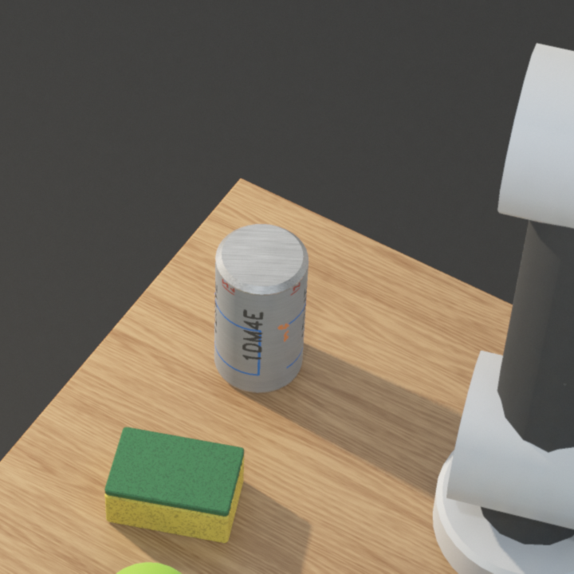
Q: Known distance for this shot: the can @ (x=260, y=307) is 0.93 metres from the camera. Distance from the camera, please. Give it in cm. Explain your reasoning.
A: Distance = 93.0 cm (your figure)
No estimate is needed, so the answer is 93.0 cm.
